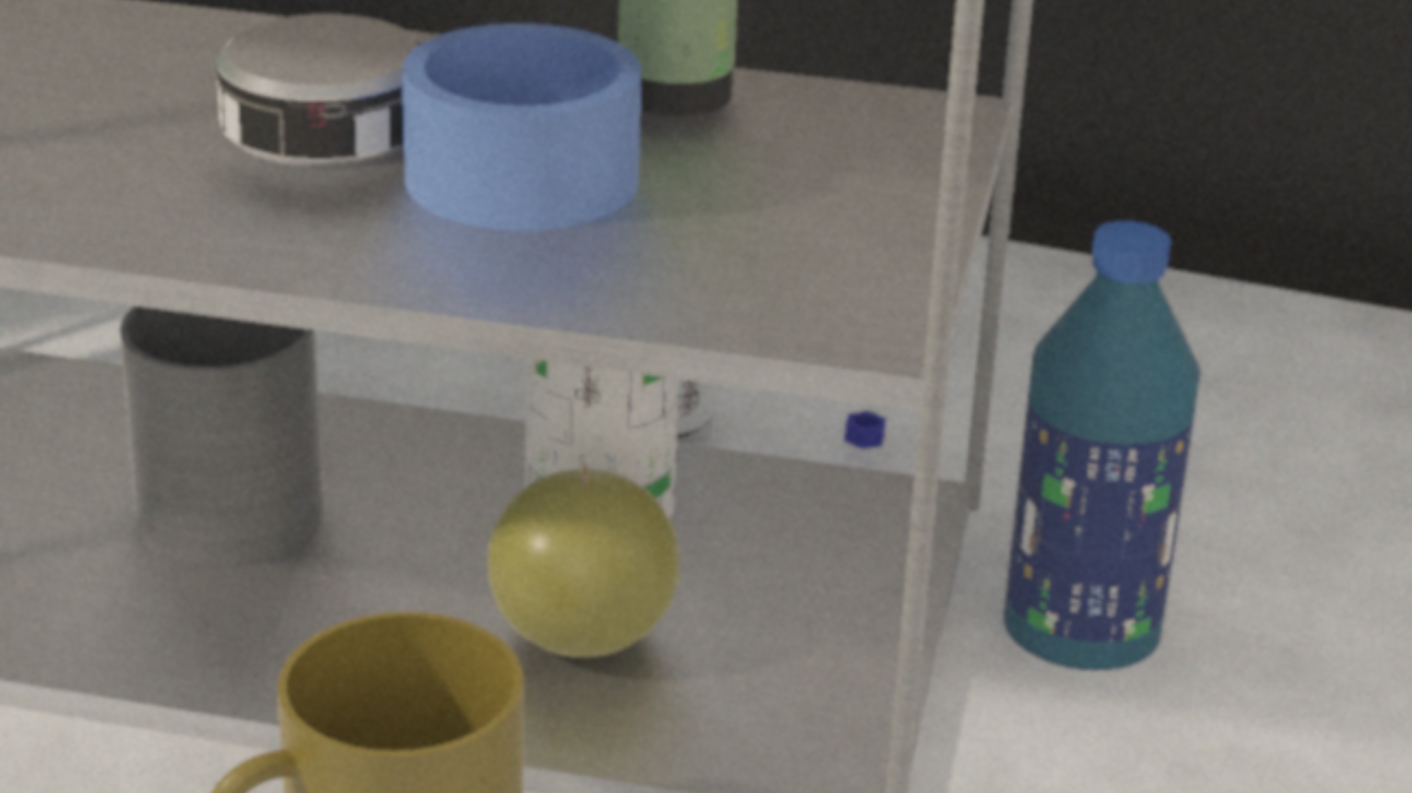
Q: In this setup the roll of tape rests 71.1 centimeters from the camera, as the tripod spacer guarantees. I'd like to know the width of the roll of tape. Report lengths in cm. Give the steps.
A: Depth = 71.1 cm (from the question)
Edges: (405, 126), (639, 126)
Size in the image = 639 - 405 = 234 px
Focal length: about 2510 px
Actual size = depth * size in the image / focal length = 71.1 * 234 / 2510 = 6.6 cm
